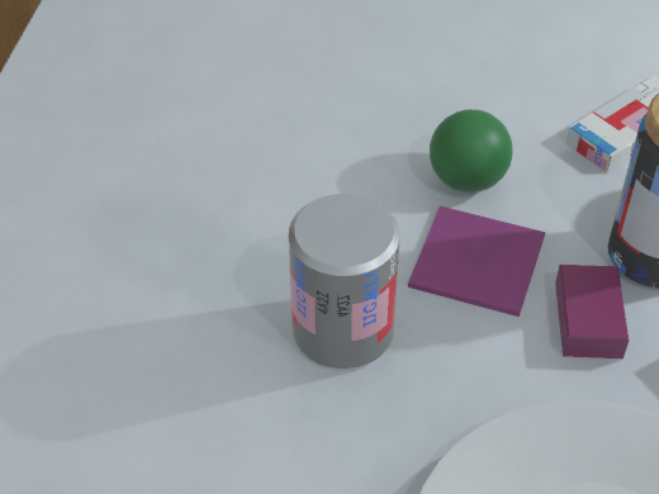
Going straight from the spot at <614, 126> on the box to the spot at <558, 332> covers 21.6 centimetres.
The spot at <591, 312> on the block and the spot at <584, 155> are 19 centimetres apart.
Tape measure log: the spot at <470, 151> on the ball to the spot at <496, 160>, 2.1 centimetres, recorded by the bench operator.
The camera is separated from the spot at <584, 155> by 90.3 centimetres.
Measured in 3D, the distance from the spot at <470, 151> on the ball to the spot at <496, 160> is 2.1 centimetres.
